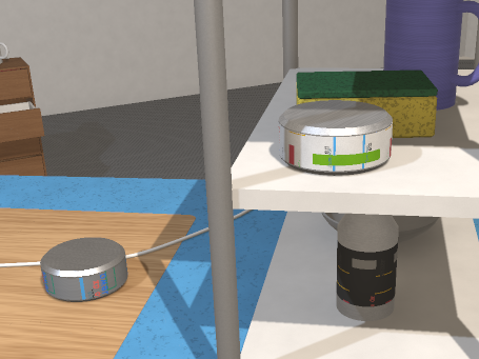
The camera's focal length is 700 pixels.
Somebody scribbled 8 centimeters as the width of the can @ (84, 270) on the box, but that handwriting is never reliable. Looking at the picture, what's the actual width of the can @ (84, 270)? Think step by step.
Distance from the camera ≈ 70.6 cm
Edges: (42, 276), (125, 262)
Span in the image = √((125 - 42)² + (276 - 262)²) = 84 px
Physical span = distance from the camera × span in the image / focal length = 70.6 × 84 / 700 = 8.5 cm
